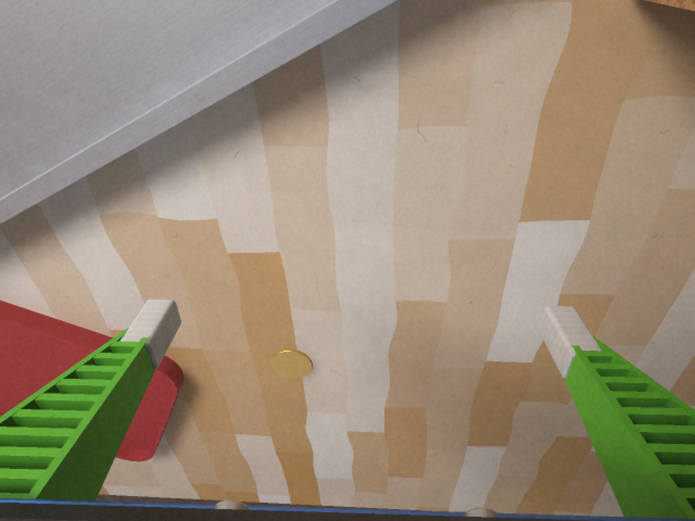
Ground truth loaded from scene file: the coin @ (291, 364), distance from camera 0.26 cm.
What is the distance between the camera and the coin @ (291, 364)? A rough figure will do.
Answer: That 0.26 cm doesn't fit this picture. I'd estimate 0.26 m.
